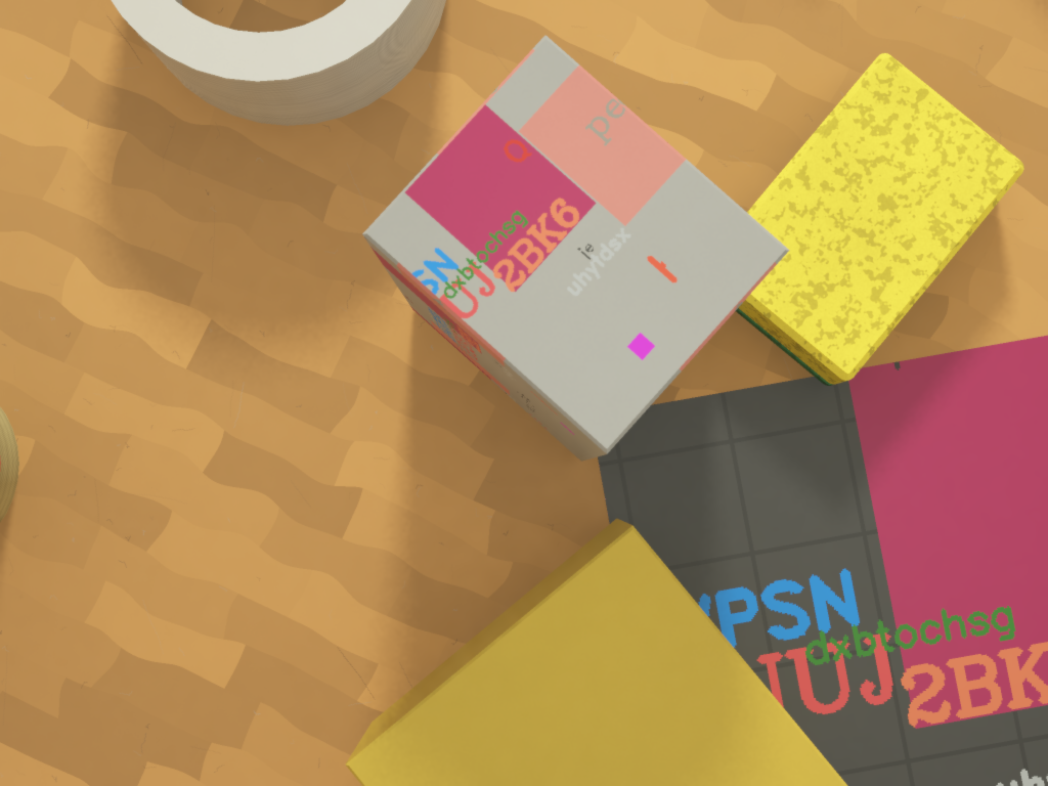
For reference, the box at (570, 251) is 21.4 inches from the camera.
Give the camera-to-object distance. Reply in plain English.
According to the information above, 21.4 inches.
